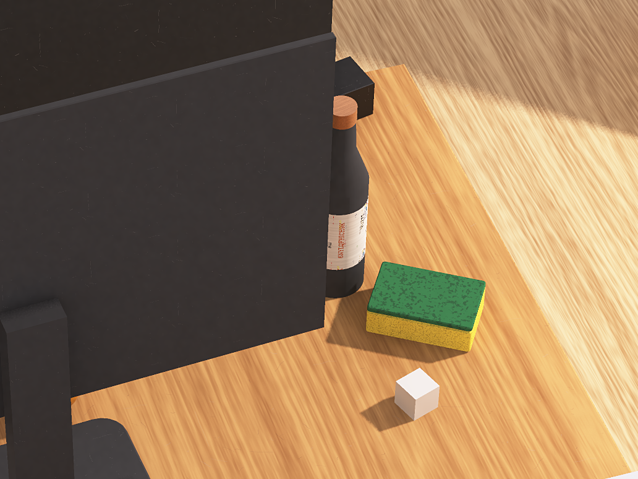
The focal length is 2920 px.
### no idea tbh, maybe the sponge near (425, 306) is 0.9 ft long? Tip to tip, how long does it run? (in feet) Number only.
0.4

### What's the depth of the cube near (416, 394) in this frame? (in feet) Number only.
9.2

